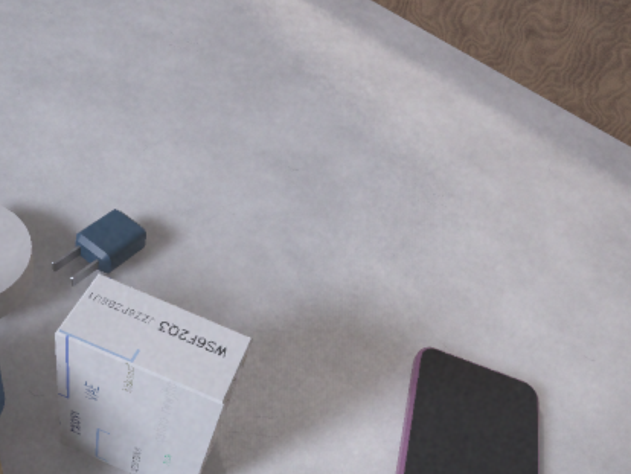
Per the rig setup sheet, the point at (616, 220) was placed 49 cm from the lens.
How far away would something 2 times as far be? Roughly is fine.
98 cm
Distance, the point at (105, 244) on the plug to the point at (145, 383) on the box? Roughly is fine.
around 13 cm
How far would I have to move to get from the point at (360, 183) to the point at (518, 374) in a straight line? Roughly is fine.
around 16 cm
